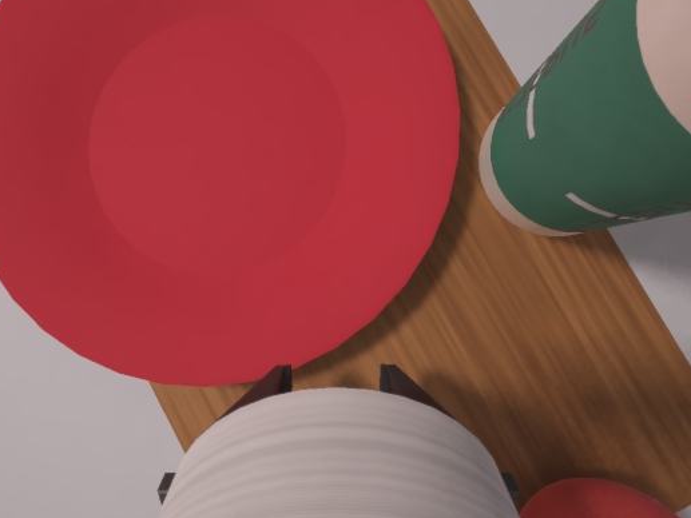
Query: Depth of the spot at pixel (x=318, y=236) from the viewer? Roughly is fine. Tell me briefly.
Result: About 18 cm from the camera.
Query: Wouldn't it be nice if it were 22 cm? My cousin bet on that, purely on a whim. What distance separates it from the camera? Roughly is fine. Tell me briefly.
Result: 18 cm, roughly.
